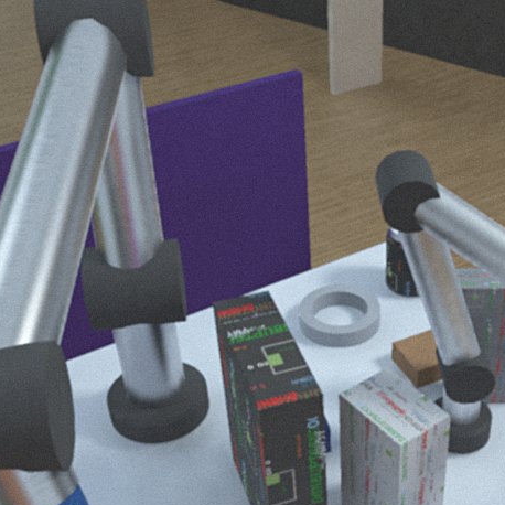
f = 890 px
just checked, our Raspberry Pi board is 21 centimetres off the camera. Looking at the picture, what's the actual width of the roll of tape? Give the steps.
Depth ~ 117.5 cm
Opposite edges: (299, 316), (379, 316)
Apparent size = 379 - 299 = 80 px
Physical size = depth * apparent size / focal length = 117.5 * 80 / 890 = 10.6 cm
